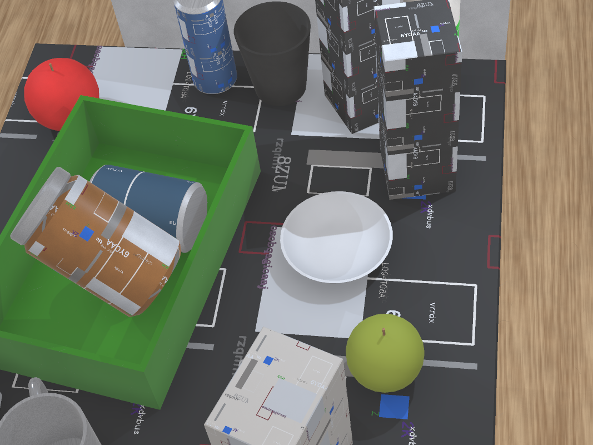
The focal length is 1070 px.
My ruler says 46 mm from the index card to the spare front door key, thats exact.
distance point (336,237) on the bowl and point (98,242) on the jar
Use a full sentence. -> As the crow flies, point (336,237) on the bowl to point (98,242) on the jar is 273 mm.
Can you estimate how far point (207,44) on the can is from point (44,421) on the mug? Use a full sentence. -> Measured point to point, point (44,421) on the mug and point (207,44) on the can are 455 mm apart.
